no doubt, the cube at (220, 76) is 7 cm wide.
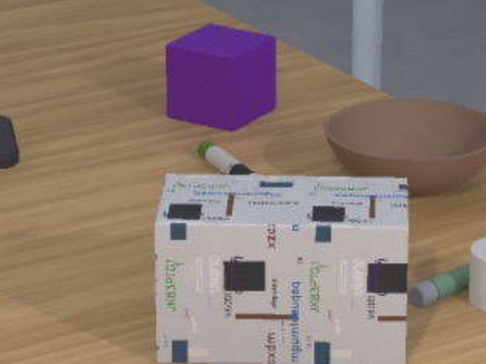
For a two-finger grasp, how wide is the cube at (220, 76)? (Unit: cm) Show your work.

Actual size = 7.0 cm, as given
No estimate is needed, so the answer is 7.0 cm.
